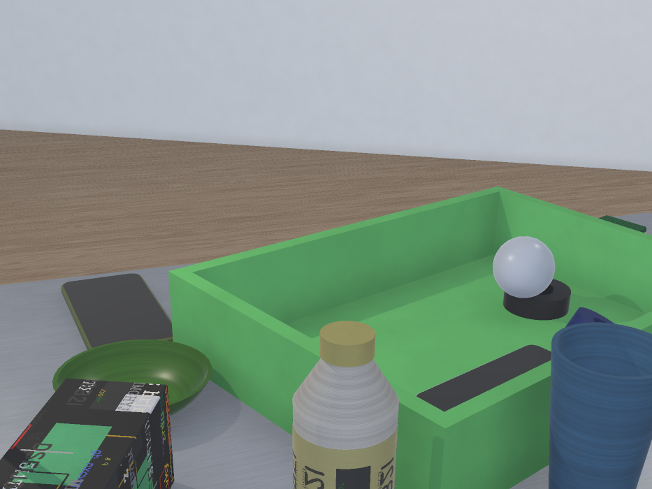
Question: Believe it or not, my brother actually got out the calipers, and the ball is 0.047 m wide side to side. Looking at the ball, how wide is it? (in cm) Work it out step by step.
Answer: Physical size = 4.7 cm (as stated)
Answer: 4.7 cm
